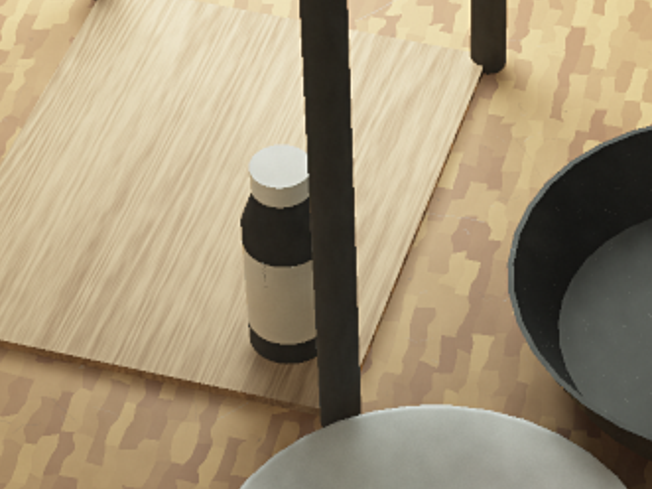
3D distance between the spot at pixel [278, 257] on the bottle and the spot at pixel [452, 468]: 13 centimeters.
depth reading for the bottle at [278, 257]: 123 centimeters.
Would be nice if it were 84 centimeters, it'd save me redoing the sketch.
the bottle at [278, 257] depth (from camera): 123 centimeters.
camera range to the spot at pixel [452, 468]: 123 centimeters.
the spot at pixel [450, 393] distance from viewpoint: 128 centimeters.
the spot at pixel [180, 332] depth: 130 centimeters.
